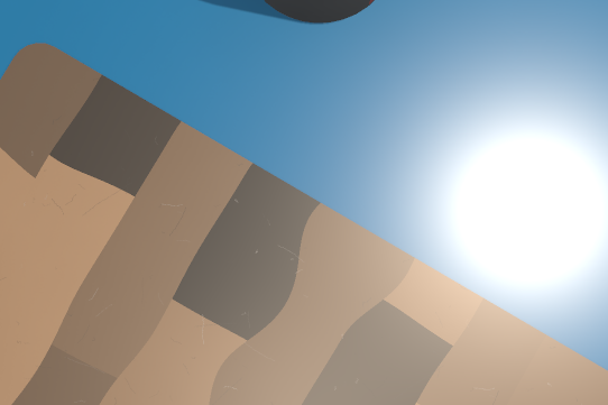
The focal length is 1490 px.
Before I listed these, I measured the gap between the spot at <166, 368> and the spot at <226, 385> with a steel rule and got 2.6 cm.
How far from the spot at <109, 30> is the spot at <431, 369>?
It comes to 19.9 cm.
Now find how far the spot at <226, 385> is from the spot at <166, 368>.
Straight line: 2.6 cm.
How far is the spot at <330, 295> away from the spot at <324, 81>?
Straight line: 9.1 cm.
